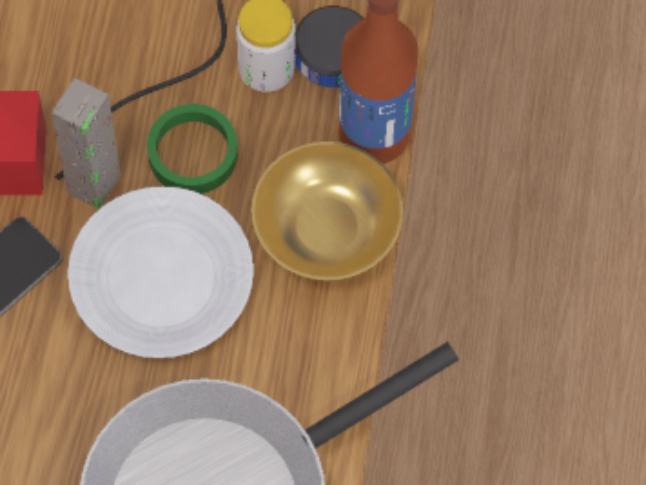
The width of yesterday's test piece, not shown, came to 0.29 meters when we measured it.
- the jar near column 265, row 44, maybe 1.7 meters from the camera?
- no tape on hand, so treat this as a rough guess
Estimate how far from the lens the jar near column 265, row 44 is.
About 2.5 meters.
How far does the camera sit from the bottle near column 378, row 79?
About 2.4 meters.
